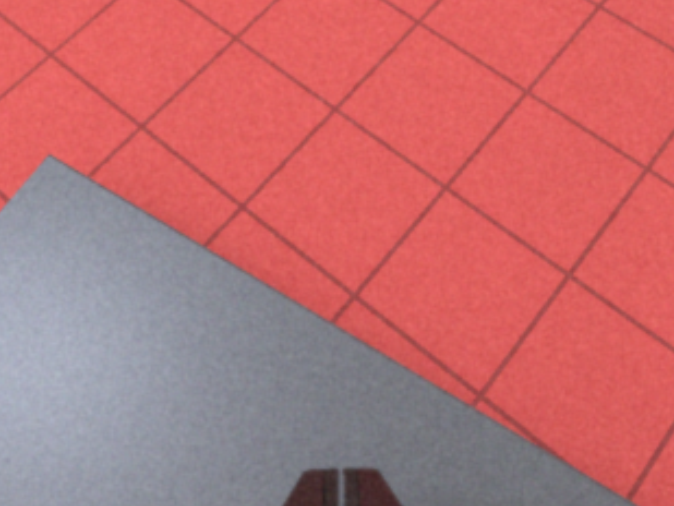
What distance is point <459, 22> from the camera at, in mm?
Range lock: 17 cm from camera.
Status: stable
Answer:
170
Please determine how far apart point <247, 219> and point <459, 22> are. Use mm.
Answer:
71
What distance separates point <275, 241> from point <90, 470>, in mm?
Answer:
57
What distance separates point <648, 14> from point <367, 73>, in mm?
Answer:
71
